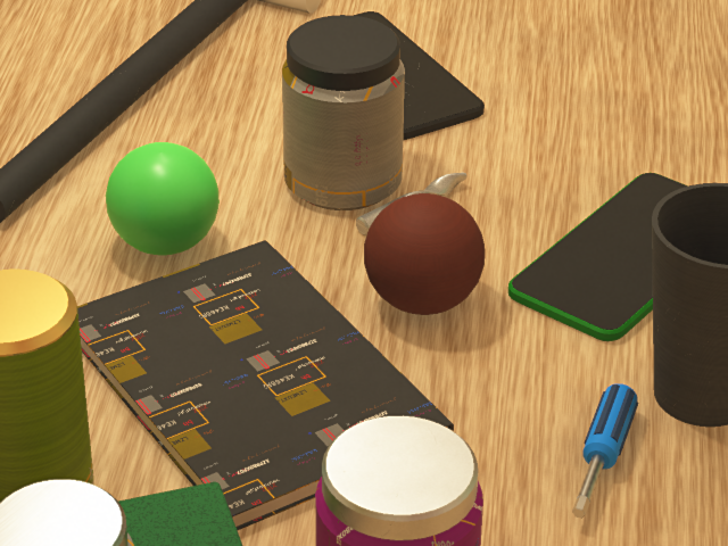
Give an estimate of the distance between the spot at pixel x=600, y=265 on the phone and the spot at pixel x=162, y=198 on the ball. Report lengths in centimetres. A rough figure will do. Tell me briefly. Around 26 cm, point to point.
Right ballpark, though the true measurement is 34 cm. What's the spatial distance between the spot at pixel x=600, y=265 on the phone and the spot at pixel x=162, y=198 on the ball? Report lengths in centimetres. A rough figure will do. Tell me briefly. According to the information above, 34 cm.
